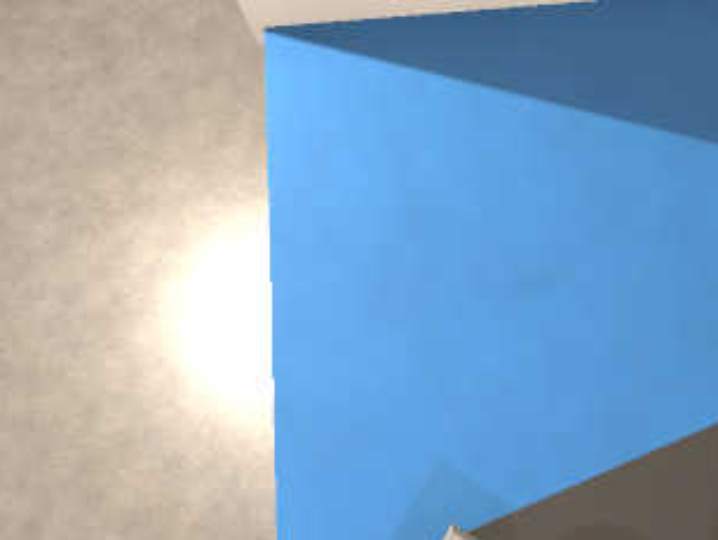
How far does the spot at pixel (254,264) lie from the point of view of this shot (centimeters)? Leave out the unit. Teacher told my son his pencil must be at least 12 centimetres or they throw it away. 127.3
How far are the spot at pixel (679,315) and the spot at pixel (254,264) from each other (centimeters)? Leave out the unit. 100.1
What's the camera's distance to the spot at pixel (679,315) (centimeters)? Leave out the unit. 37.1
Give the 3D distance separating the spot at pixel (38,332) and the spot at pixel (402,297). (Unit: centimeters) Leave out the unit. 112.8
